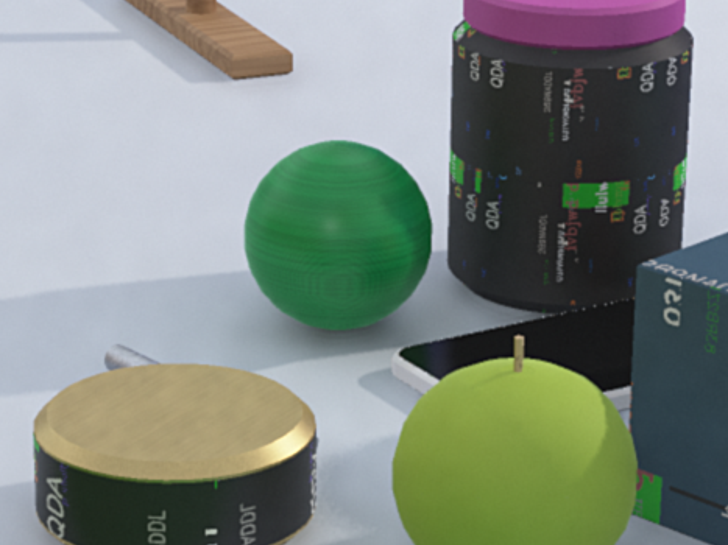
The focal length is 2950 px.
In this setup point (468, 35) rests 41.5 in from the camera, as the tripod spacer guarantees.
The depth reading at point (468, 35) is 41.5 in.
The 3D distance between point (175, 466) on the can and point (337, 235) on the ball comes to 7.1 in.
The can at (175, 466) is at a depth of 33.4 in.
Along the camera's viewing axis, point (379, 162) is 40.3 in out.
